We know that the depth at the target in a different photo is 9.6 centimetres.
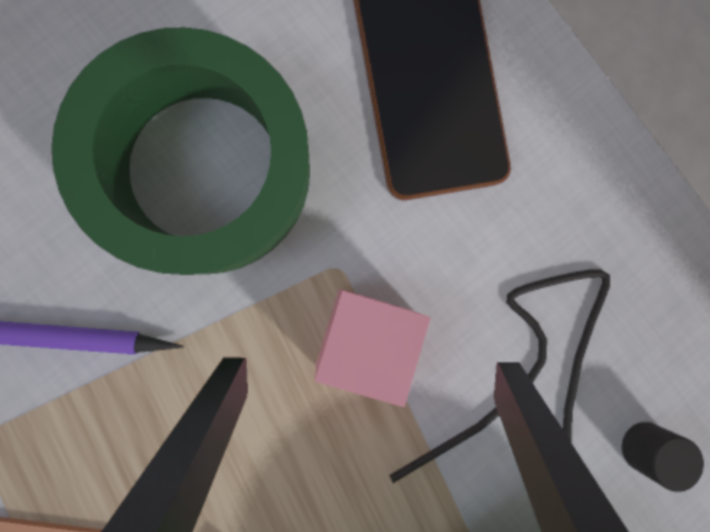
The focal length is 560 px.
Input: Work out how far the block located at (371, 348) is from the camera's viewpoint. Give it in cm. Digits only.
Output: 25.6
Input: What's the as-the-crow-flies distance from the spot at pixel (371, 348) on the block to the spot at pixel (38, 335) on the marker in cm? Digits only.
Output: 16.2
